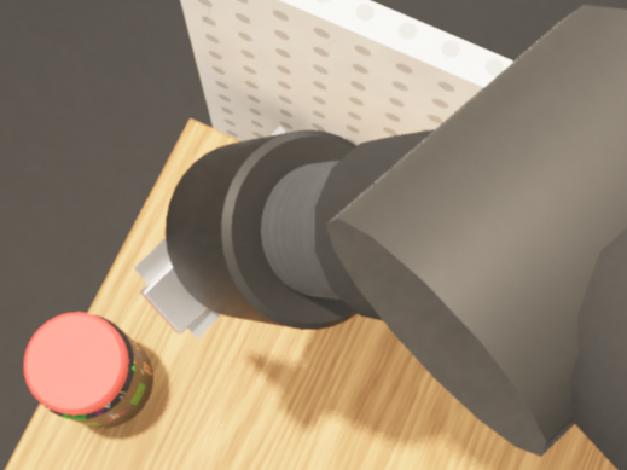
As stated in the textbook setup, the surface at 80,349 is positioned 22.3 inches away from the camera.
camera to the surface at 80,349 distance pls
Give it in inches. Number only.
22.3
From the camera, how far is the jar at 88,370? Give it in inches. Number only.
22.2
